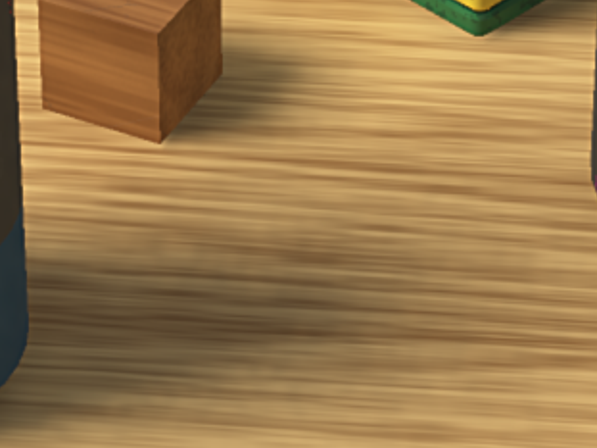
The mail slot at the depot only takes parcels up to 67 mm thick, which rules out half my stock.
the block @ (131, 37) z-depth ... 964 mm
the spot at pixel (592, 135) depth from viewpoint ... 957 mm
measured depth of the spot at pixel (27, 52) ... 1004 mm
